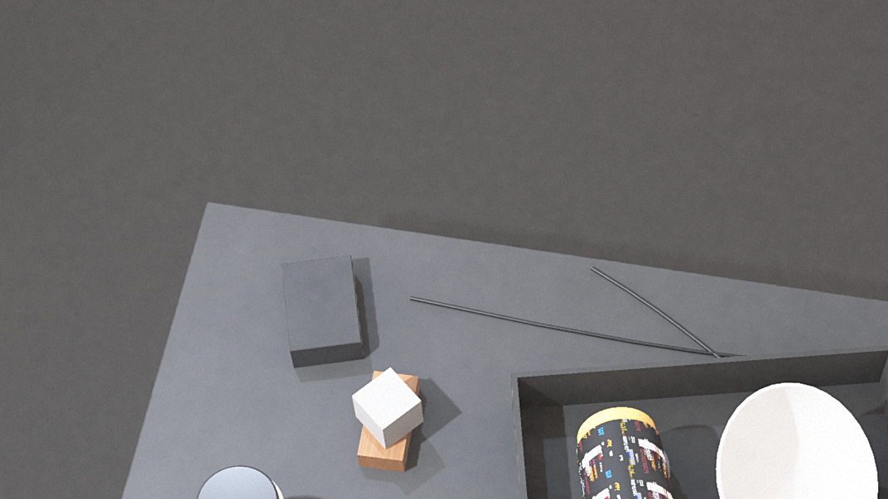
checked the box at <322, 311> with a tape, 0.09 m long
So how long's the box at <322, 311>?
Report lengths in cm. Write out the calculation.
Physical size = 9.0 cm (your figure)
No estimate is needed, so the answer is 9.0 cm.
